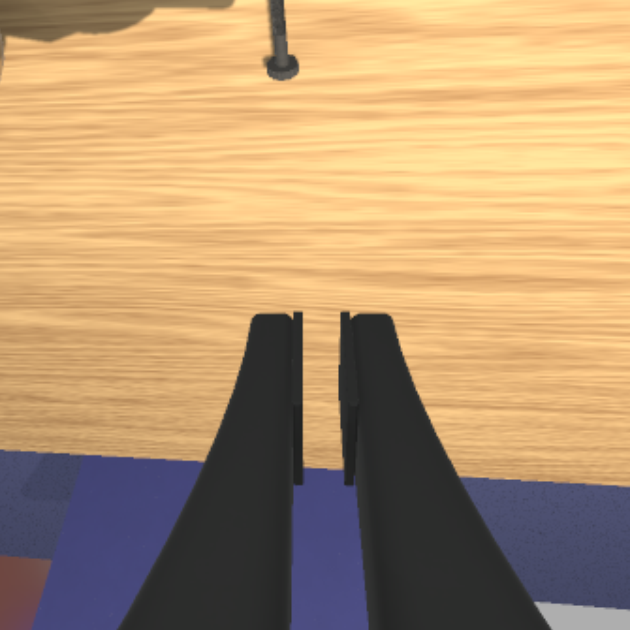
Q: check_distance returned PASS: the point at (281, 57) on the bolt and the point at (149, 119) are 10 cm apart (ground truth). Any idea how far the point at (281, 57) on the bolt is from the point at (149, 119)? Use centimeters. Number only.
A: 10
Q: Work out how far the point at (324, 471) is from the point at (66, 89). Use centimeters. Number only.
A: 170.6
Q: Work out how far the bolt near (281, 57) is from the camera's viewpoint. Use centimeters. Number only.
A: 32.1
